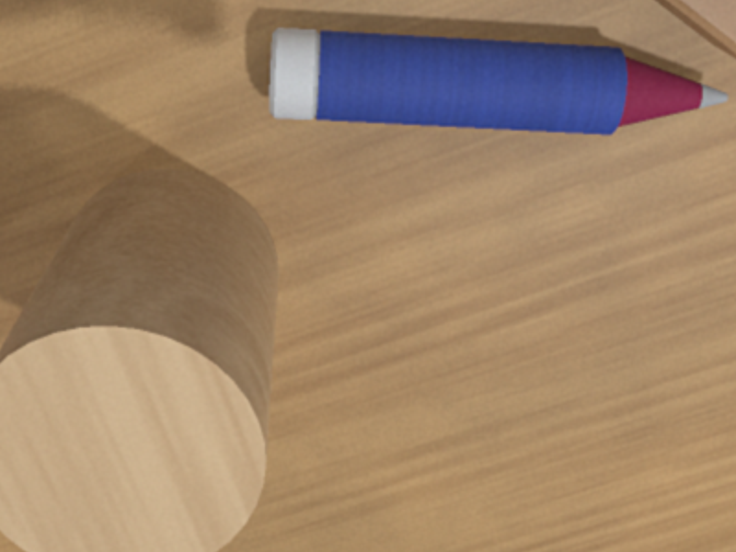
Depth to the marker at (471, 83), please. Somewhere near 20.9 cm.
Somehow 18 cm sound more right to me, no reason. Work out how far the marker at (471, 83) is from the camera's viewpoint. It's 20.9 cm away.
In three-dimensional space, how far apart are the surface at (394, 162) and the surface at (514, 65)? I get 3.7 cm.
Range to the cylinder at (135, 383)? Its depth is about 16.6 cm.
